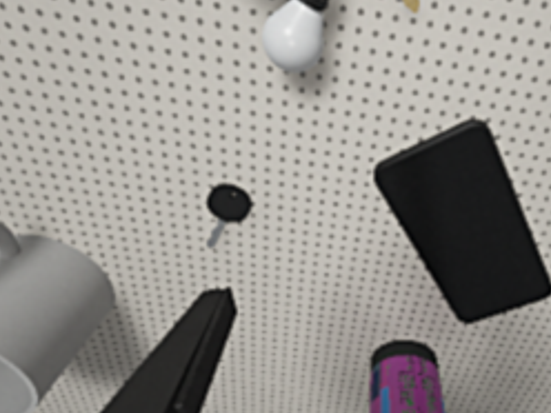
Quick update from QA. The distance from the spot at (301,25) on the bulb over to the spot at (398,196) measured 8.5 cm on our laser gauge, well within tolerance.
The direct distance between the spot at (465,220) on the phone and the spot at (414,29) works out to 9 cm.
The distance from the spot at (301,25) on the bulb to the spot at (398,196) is 8.5 cm.
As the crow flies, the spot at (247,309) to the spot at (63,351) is 8.7 cm.
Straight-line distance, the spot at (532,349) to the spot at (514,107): 16.4 cm.
